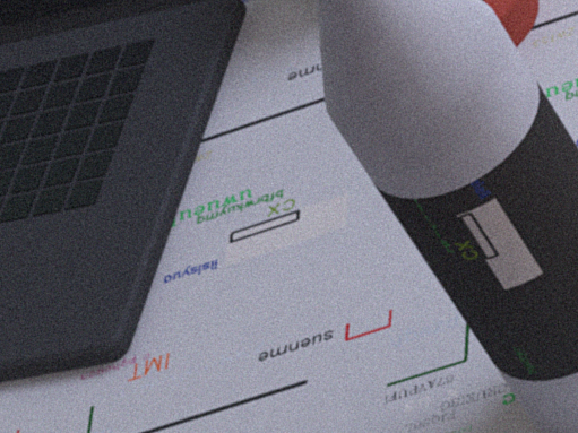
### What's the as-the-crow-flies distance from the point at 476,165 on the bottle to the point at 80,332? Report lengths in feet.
Around 1.1 feet

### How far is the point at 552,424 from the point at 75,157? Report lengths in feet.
Around 1.2 feet

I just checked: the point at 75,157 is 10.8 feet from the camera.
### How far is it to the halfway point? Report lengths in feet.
5.4 feet

